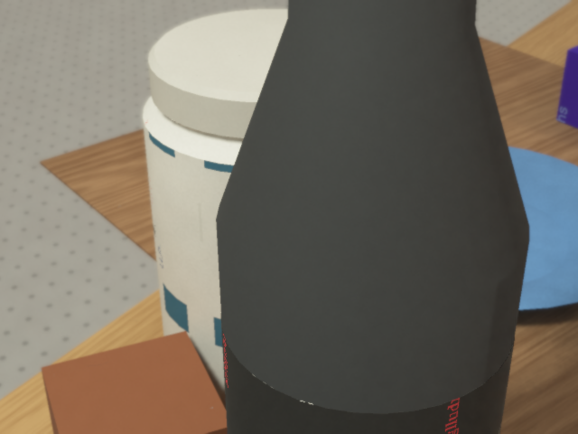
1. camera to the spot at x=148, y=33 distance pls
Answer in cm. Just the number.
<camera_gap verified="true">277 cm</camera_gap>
277
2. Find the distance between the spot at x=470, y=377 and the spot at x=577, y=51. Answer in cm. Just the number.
41
